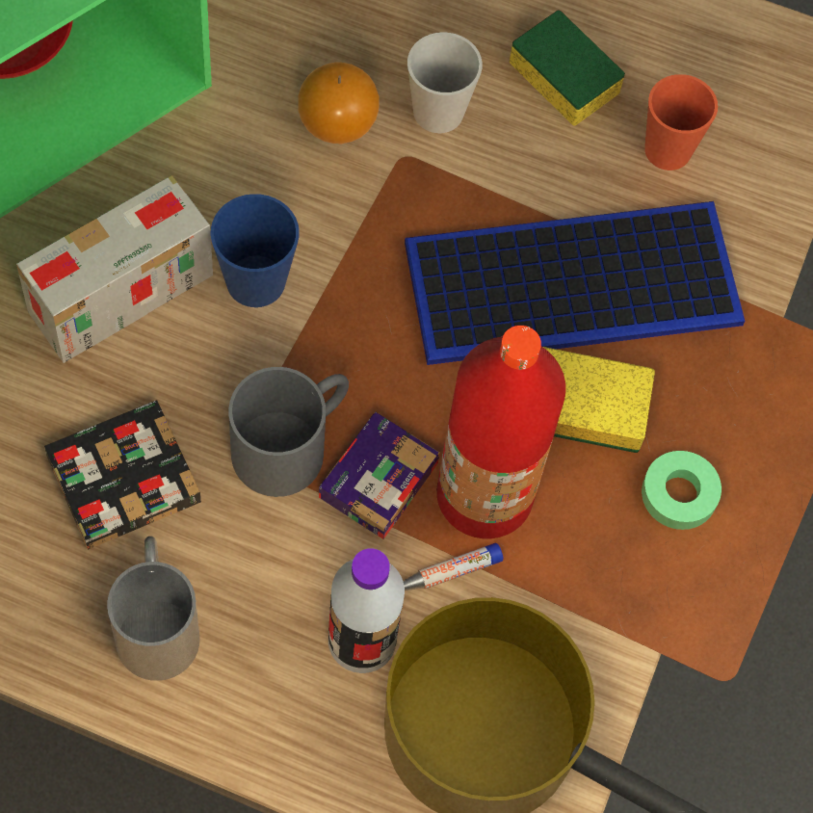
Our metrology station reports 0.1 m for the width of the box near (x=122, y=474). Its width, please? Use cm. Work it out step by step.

Actual size = 10.0 cm, as given
There's nothing to calculate: the width is 10.0 cm.
